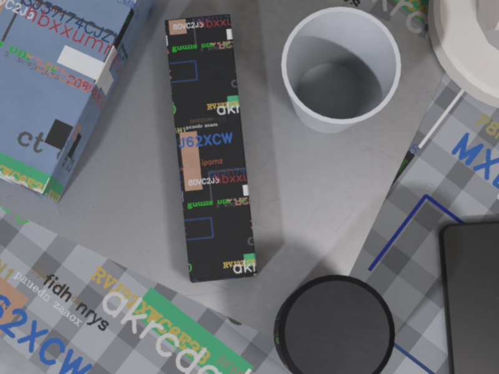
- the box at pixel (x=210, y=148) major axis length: 187 millimetres
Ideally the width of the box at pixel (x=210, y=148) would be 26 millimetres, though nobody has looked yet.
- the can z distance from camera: 755 millimetres
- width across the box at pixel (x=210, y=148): 46 millimetres
